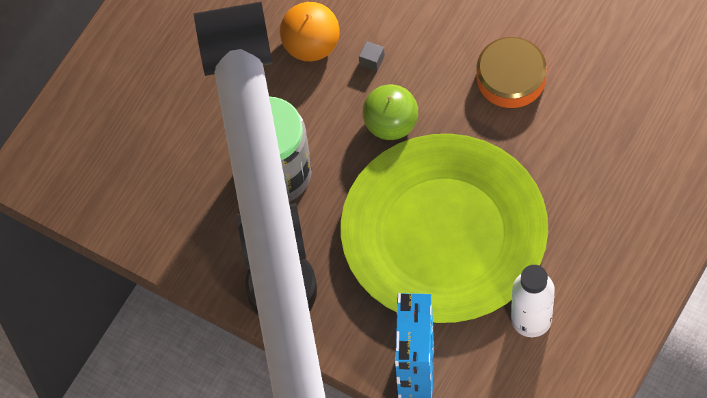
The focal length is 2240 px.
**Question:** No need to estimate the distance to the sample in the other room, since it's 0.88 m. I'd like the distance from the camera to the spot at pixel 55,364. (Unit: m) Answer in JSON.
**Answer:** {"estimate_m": 3.42}

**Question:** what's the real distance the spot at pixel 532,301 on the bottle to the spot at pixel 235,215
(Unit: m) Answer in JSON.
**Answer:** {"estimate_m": 0.4}

